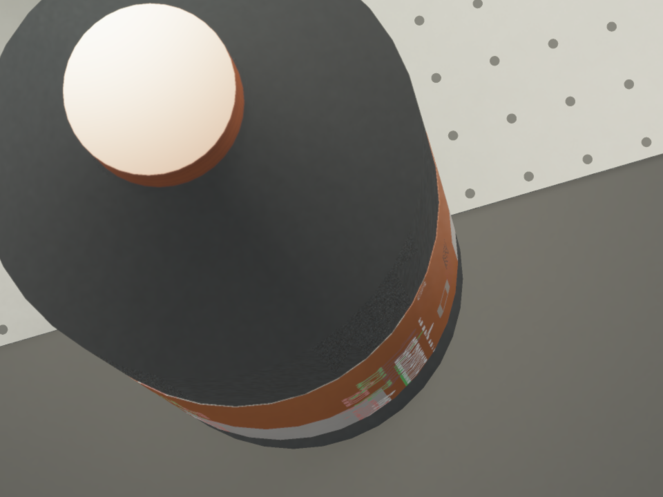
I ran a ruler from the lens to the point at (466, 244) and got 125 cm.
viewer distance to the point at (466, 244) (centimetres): 125
